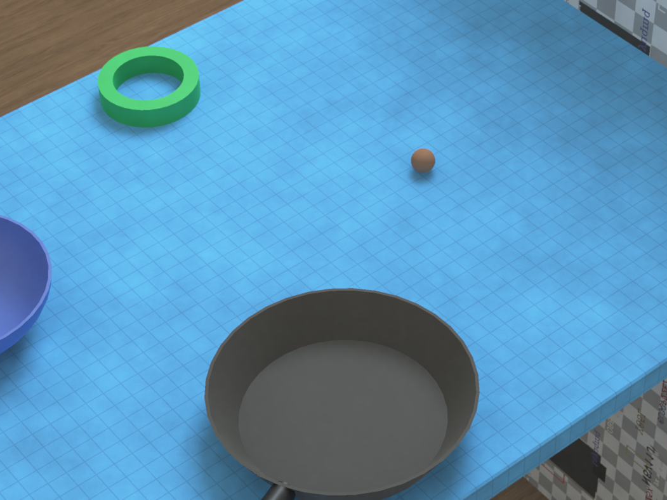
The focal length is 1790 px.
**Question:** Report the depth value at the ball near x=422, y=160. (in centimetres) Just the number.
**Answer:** 180

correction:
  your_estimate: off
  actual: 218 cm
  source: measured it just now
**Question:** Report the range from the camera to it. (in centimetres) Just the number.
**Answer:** 218

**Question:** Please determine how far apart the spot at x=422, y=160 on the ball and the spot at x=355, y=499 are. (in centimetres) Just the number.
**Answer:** 53

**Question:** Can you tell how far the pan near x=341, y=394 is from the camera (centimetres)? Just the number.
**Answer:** 194

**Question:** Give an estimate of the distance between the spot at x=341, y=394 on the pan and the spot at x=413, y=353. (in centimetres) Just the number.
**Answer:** 10

